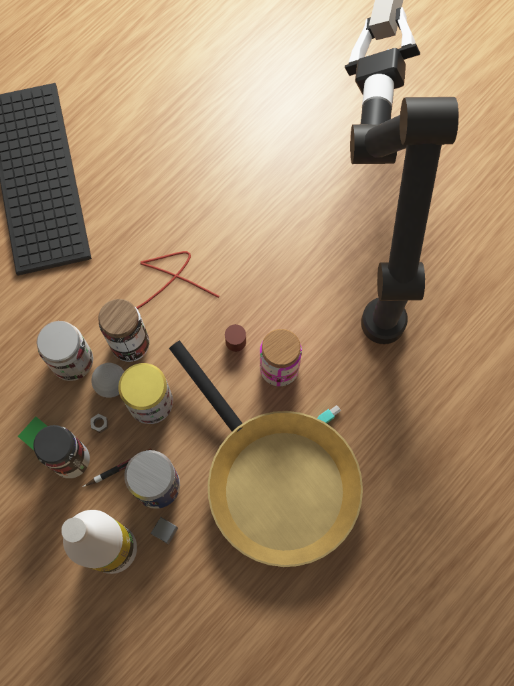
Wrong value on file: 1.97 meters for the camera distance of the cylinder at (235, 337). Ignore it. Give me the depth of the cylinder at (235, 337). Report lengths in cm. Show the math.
Actual size ≈ 3.4 cm
Edge pixels: (225, 337), (245, 337)
Size in pixels = 245 - 225 = 20 px
Focal length ≈ 870 px
Depth = focal length * actual size / size in pixels = 870 * 3.4 / 20 = 147.9 cm
